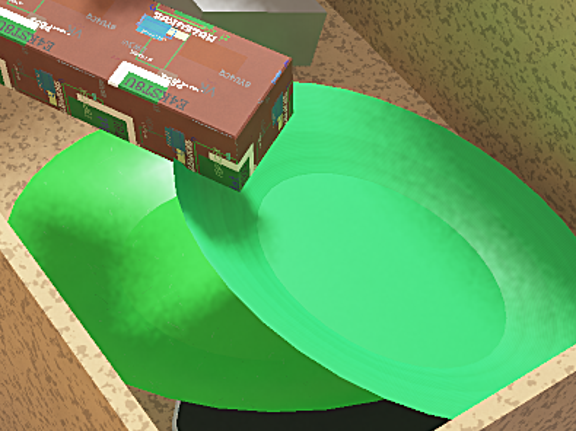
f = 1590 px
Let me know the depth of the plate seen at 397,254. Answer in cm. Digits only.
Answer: 67.3
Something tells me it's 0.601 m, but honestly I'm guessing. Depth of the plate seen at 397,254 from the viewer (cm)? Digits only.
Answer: 67.3
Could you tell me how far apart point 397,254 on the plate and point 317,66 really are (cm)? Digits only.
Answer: 20.2
